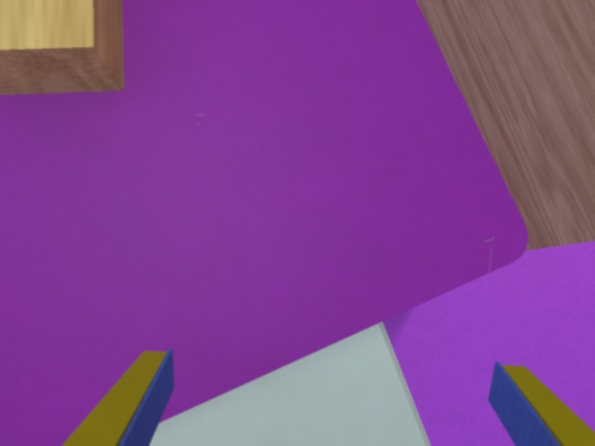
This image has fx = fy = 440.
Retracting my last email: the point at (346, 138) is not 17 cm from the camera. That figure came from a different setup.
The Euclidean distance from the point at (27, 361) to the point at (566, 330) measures 113 cm.
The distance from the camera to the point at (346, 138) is 15 cm.
